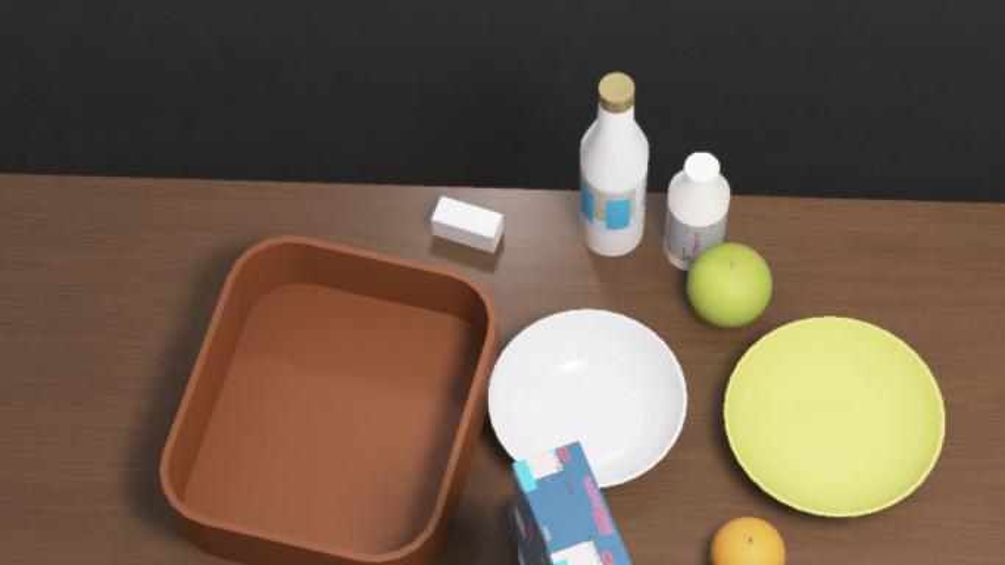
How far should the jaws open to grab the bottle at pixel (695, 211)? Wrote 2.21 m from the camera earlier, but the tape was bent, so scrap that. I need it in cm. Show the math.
Distance from the camera ~ 180.4 cm
Edges: (667, 209), (725, 214)
Apparent span = sqrt((725 - 667)**2 + (214 - 209)**2) = 58 px
Focal length ~ 2010 px
True span = distance from the camera * apparent span / focal length = 180.4 * 58 / 2010 = 5.2 cm
